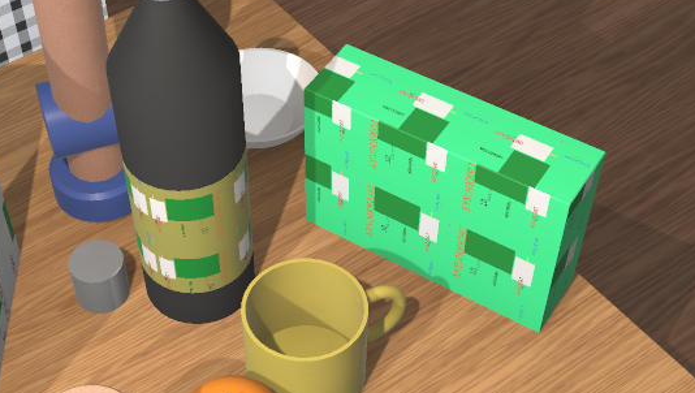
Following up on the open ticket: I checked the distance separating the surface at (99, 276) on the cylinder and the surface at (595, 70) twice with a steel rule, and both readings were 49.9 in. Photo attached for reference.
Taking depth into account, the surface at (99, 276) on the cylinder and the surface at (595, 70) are 49.9 in apart.
